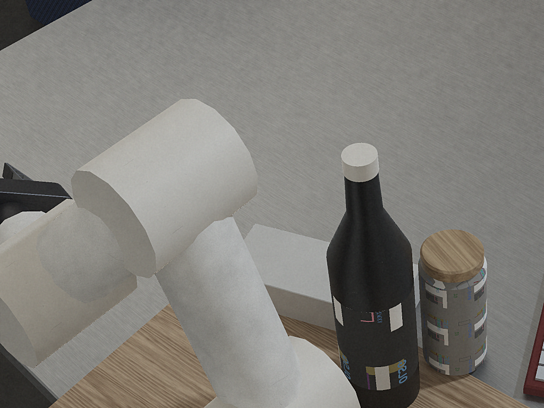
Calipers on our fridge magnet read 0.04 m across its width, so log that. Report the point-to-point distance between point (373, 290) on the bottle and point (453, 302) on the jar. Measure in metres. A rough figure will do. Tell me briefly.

~0.1 m

